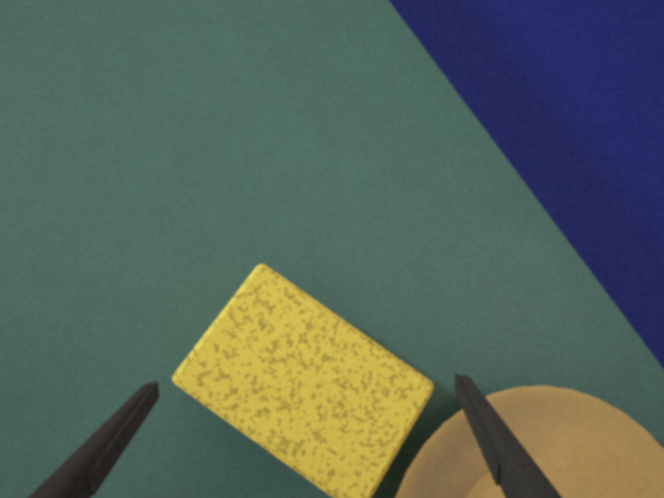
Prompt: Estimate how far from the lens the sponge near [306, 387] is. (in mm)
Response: 206

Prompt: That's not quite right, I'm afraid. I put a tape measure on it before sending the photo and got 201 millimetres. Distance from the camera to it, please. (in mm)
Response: 201

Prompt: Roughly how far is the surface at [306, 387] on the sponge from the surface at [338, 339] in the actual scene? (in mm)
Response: 23

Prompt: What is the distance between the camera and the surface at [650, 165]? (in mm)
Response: 1298

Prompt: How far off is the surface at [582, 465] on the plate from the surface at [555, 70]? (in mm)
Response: 1342

